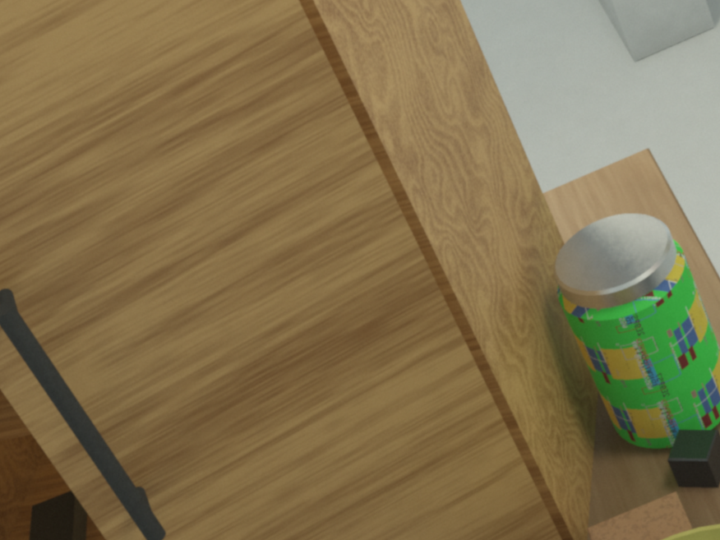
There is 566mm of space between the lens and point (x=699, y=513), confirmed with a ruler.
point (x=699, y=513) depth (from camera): 566mm
